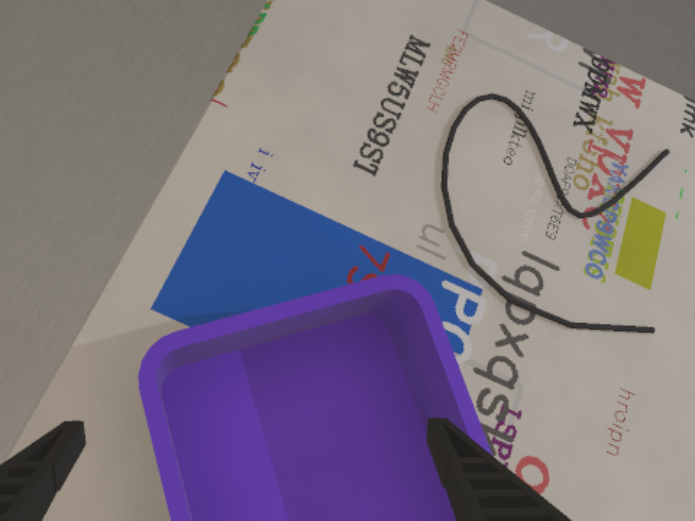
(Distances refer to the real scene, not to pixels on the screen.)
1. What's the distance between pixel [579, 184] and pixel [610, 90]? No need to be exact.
8 cm.
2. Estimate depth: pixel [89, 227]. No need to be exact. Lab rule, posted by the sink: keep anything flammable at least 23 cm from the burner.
126 cm.
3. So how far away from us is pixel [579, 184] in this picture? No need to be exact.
42 cm.
